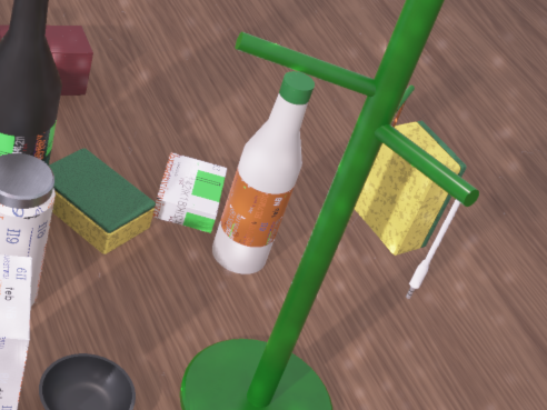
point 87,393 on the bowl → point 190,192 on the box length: 285 mm
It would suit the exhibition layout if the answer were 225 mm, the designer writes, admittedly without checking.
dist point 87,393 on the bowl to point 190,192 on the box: 285 mm
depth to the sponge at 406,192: 884 mm
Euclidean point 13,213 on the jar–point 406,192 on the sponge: 334 mm
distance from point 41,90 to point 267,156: 226 mm
